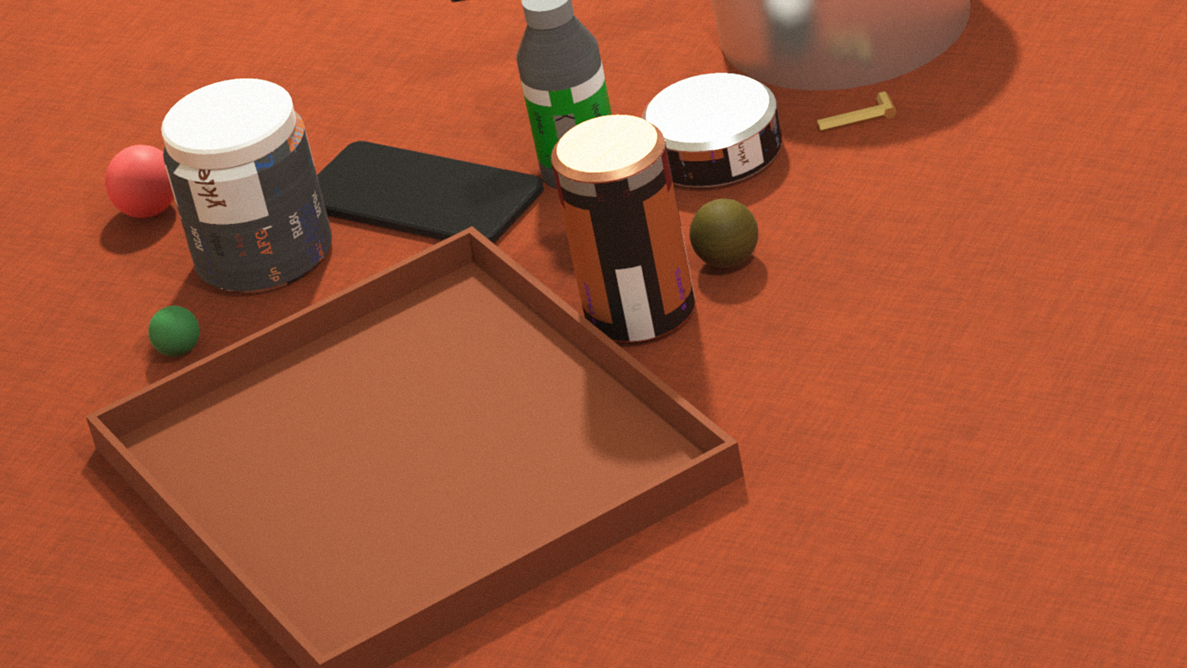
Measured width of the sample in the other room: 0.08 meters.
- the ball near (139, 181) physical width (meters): 0.04
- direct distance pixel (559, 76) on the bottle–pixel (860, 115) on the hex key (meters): 0.2
